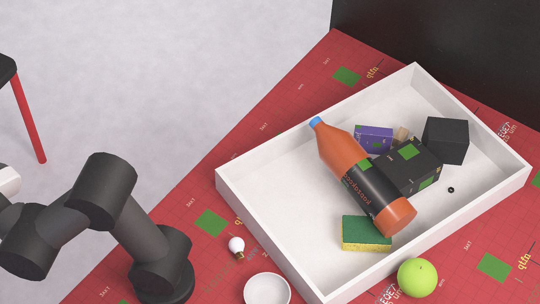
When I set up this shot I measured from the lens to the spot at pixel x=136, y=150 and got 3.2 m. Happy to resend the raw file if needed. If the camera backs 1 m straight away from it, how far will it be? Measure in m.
Going by the figure you gave, it's 4.2 m.
